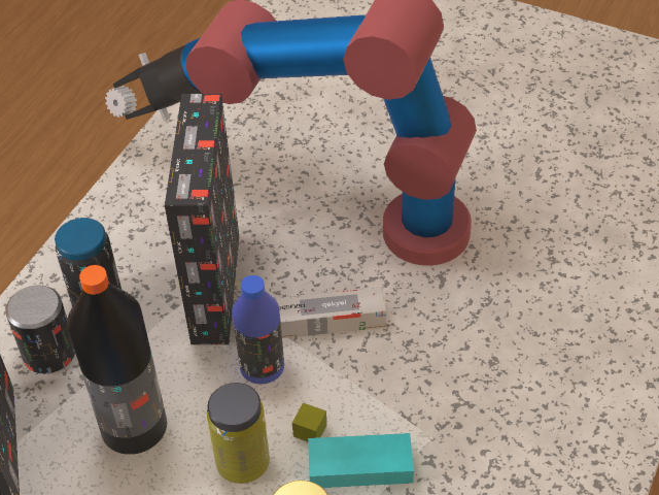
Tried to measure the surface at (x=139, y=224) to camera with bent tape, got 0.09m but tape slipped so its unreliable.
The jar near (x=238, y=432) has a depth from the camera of 1.45m.
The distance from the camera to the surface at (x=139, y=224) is 1.84m.
